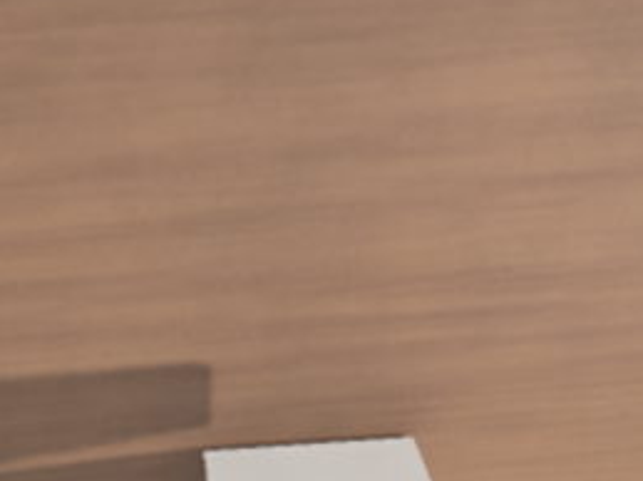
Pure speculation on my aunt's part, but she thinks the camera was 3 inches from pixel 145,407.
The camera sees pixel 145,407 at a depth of 5 inches.
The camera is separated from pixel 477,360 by 5.3 inches.
